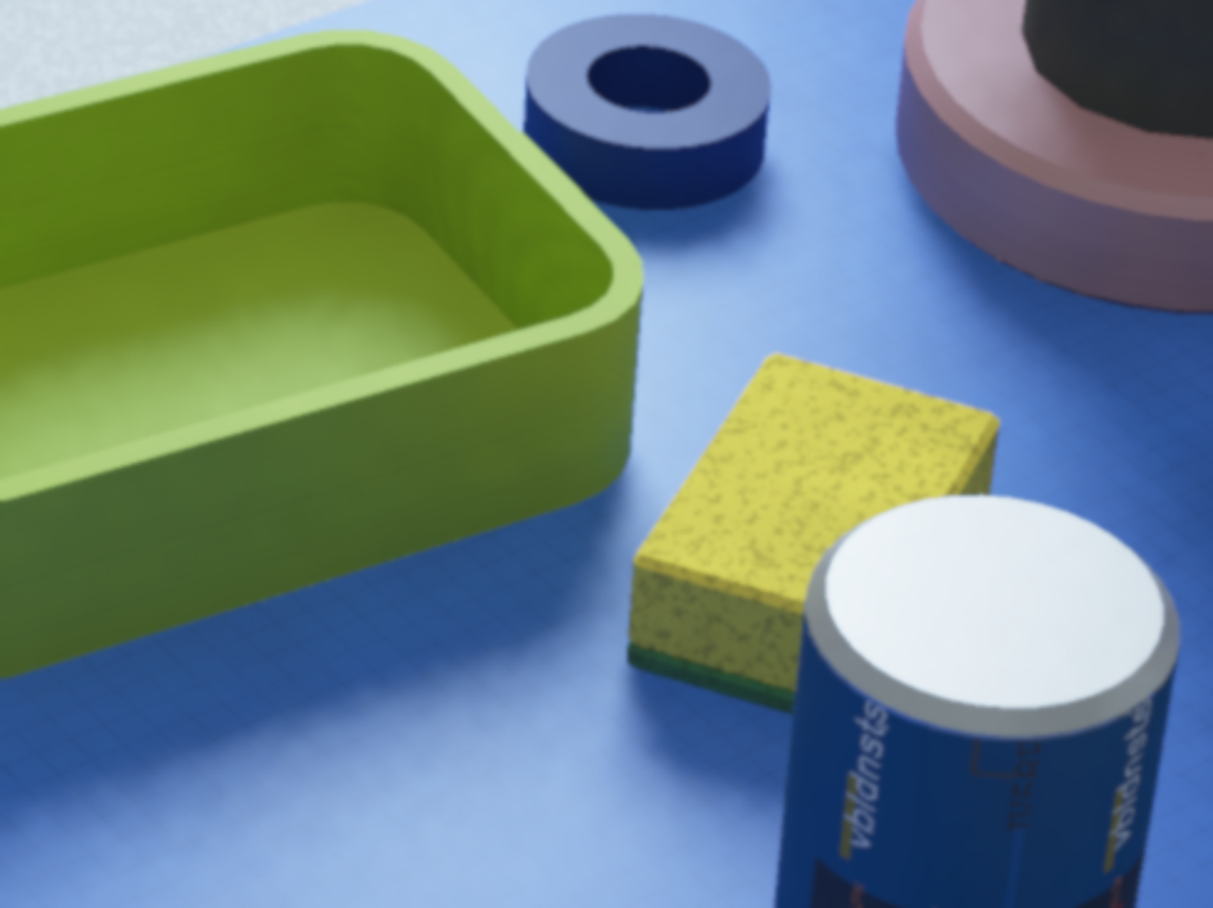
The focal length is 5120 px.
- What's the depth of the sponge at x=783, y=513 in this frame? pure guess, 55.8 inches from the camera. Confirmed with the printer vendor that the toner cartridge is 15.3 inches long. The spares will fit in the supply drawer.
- Around 45.1 inches.
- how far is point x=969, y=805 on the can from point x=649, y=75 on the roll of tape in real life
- Just about 15.2 inches.
